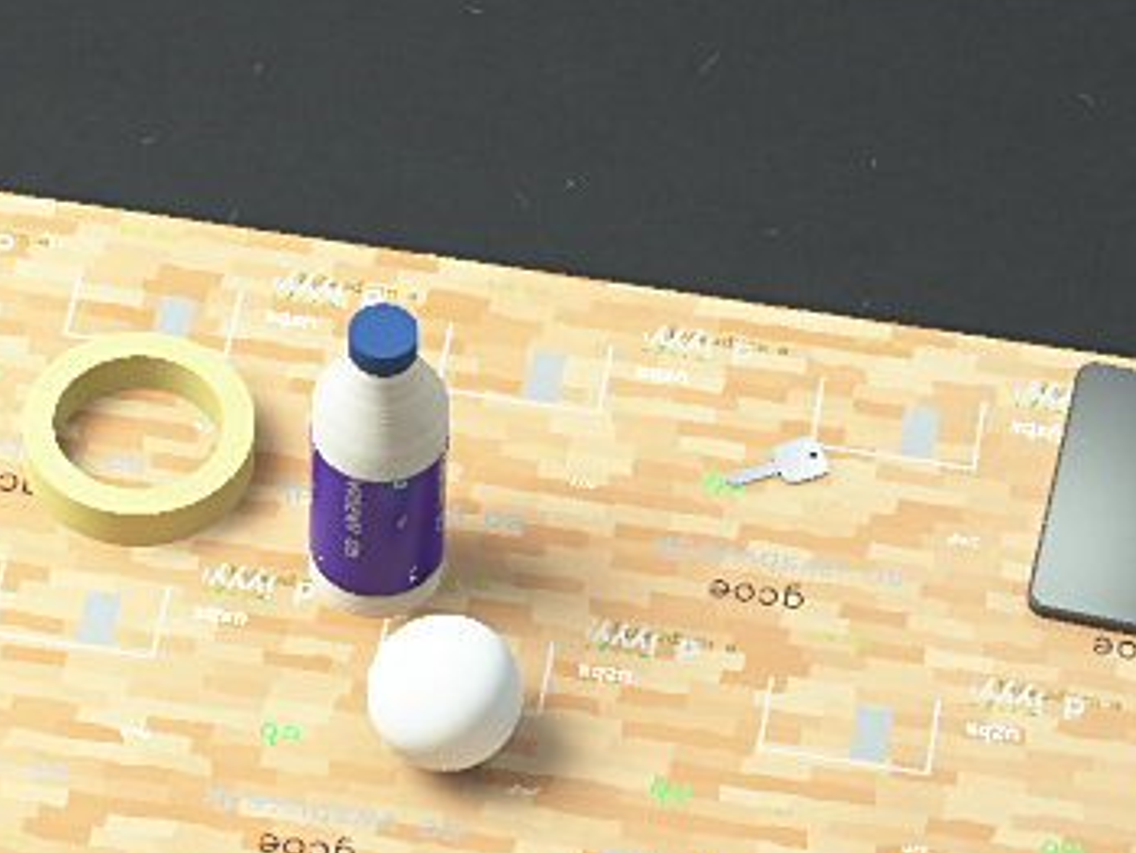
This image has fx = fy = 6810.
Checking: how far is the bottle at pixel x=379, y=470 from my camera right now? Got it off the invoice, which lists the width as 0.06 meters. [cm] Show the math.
Physical size = 6.0 cm (from the question)
Edges: (314, 460), (447, 460)
Size in pixels = 447 - 314 = 133 px
Depth = focal length · physical size / size in pixels = 6810 · 6.0 / 133 = 307.2 cm
